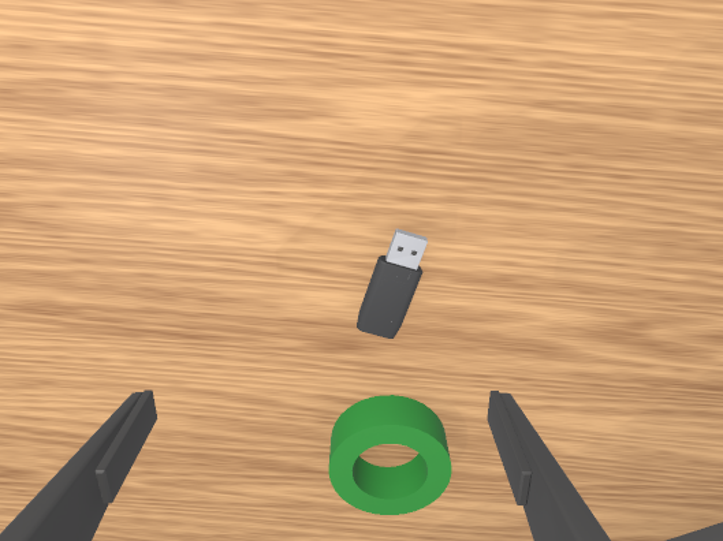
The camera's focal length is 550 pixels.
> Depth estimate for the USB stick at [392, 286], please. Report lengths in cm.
approx. 21 centimeters
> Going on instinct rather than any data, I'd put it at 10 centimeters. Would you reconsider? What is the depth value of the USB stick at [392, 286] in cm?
approx. 21 centimeters
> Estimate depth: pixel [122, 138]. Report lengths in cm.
approx. 19 centimeters
